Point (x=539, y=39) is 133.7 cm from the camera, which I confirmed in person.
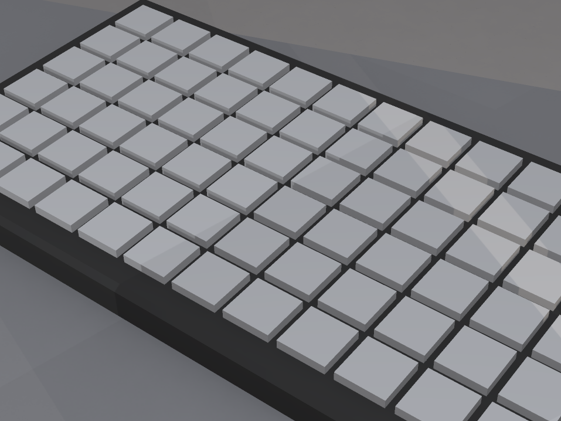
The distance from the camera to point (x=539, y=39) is 133.7 cm.
